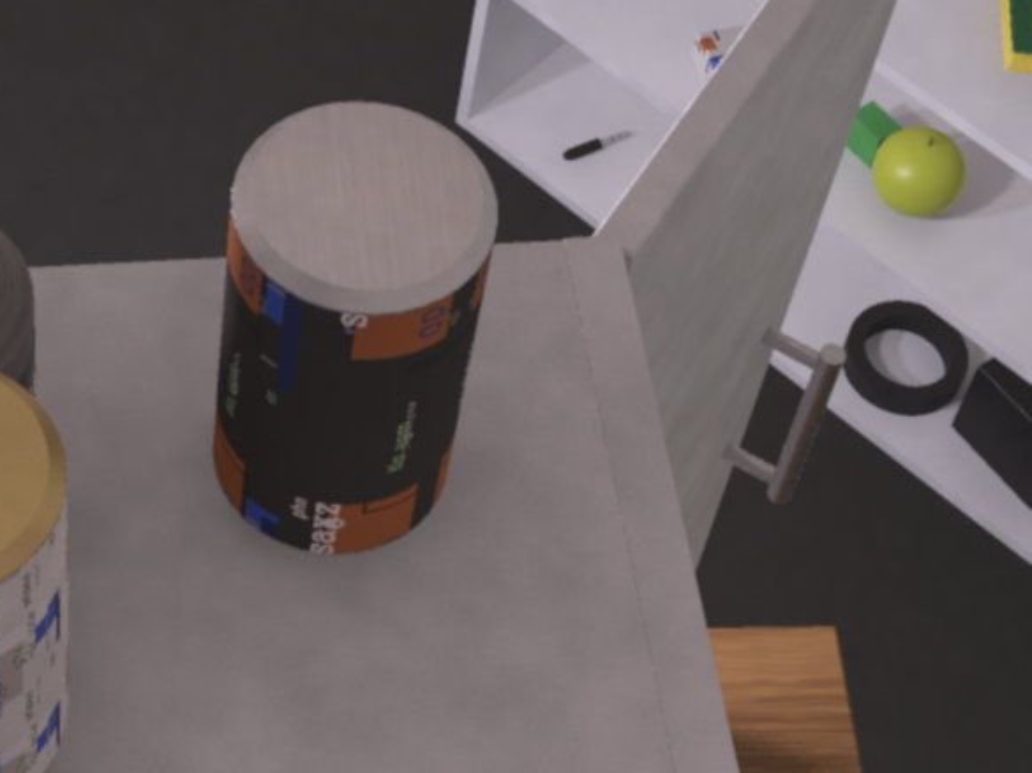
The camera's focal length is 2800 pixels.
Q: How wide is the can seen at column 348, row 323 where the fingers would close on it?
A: In reality, the can seen at column 348, row 323 is 64mm wide.
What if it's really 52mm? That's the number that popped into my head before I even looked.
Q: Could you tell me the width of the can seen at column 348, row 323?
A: The true width of the can seen at column 348, row 323 is 64mm.
